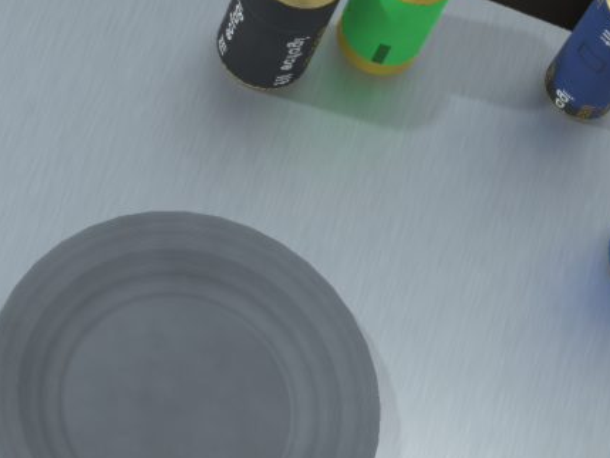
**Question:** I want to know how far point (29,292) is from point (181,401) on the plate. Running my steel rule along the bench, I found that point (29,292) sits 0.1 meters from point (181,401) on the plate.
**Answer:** 0.1 meters

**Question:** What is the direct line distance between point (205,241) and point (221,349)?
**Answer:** 0.06 meters

